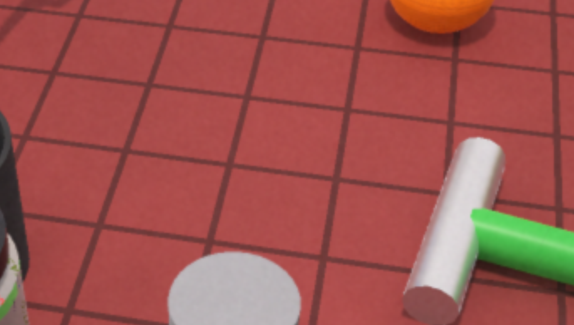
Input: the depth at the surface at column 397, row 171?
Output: About 25 inches.
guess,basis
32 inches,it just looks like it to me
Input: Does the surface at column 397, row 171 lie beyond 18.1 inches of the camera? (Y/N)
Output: Y.
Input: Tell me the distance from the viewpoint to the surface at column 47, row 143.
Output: About 25 inches.
